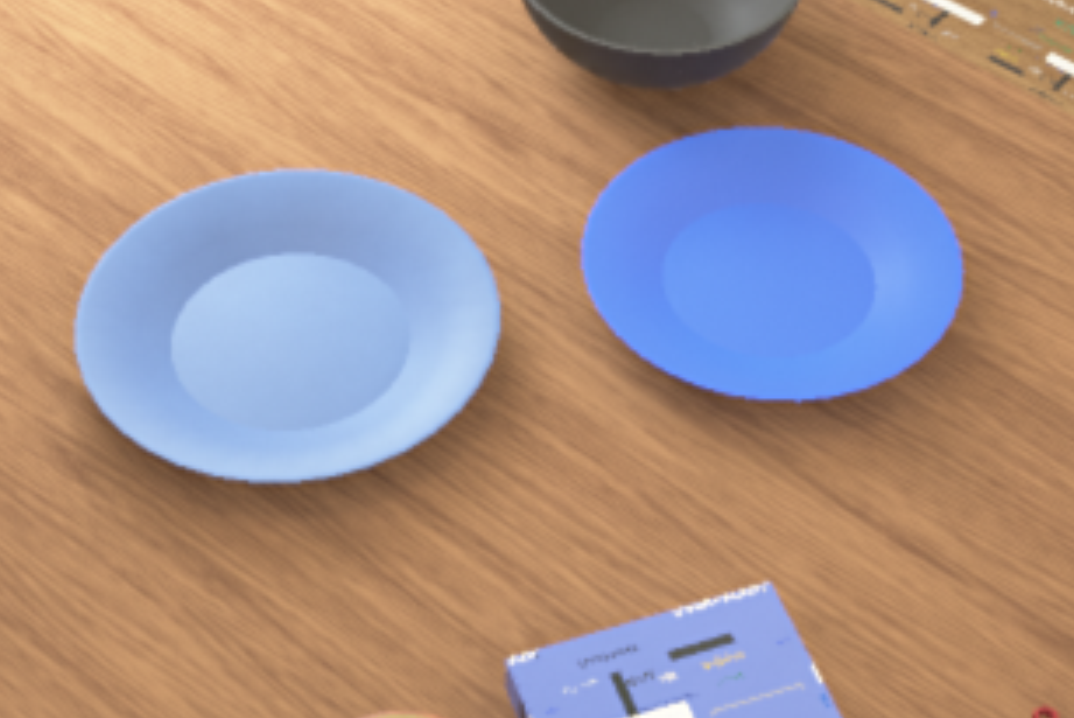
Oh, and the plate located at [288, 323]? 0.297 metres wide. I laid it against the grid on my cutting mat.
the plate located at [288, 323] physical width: 0.297 metres.
